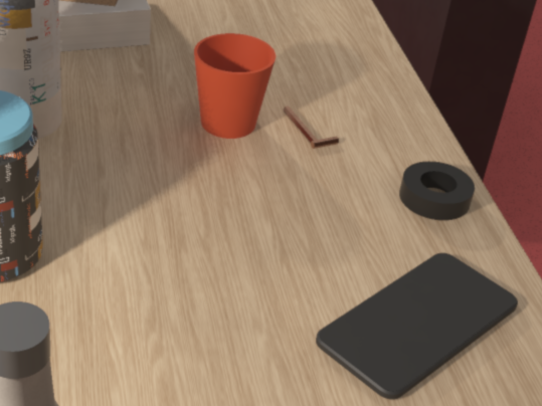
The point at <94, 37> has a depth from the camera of 105 cm.
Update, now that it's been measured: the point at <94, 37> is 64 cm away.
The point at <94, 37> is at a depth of 64 cm.
